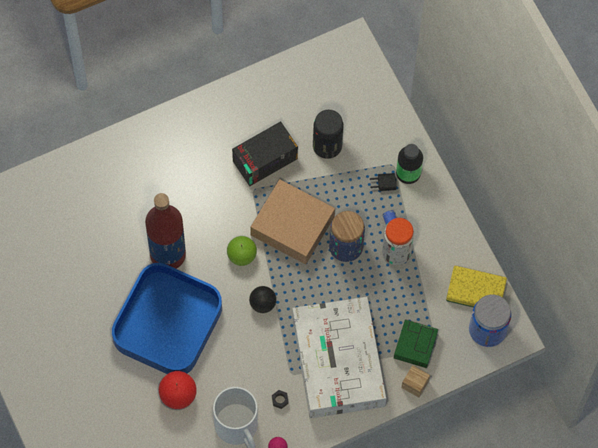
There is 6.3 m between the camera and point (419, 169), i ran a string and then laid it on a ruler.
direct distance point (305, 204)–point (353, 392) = 0.57 m
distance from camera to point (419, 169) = 6.3 m
